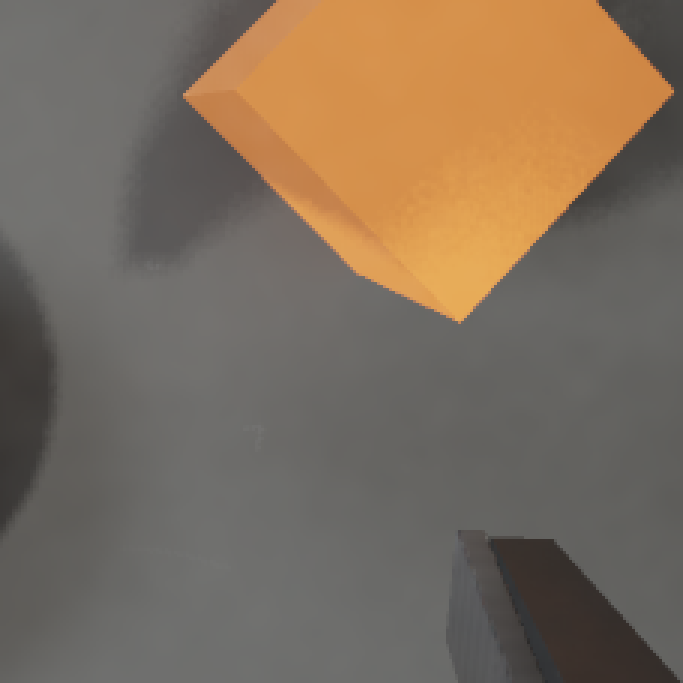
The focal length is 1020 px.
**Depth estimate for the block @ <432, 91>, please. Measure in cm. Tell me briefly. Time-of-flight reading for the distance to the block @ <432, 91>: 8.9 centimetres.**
The depth of the block @ <432, 91> is 8.9 centimetres.

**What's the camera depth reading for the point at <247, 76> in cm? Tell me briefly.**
The point at <247, 76> has a depth from the camera of 8.4 centimetres.

